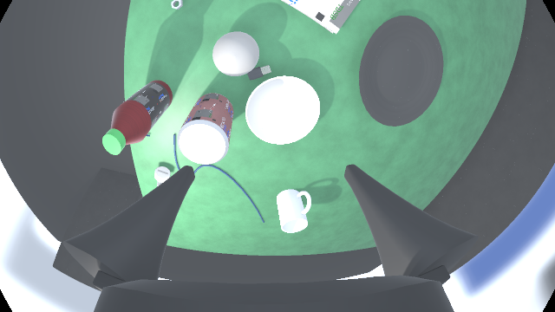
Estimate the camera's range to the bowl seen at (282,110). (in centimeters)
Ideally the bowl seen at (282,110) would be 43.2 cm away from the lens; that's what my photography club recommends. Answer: Approx. 34.4 cm
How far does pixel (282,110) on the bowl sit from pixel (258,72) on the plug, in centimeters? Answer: Approx. 8.6 cm
